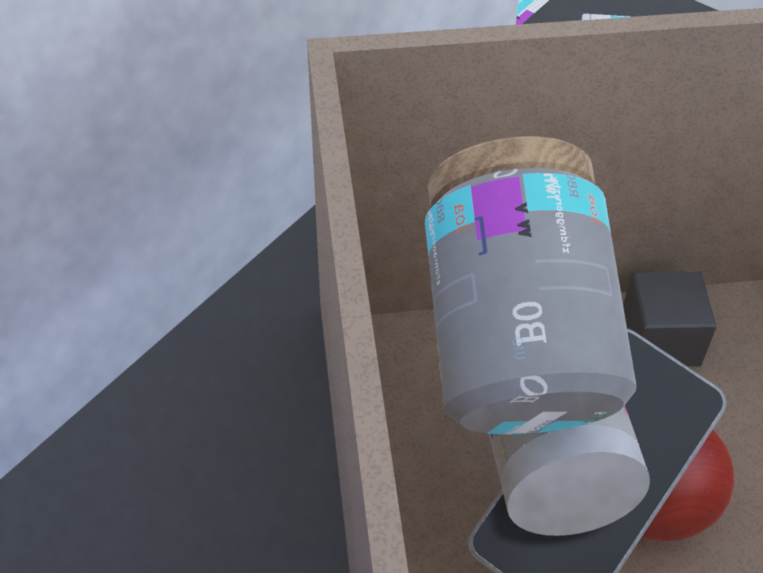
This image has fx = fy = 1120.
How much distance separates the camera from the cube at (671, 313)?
680 millimeters from the camera.
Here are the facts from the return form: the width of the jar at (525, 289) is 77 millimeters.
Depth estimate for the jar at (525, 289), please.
444 millimeters.
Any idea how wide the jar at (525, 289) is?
The stated value is 77 millimeters.
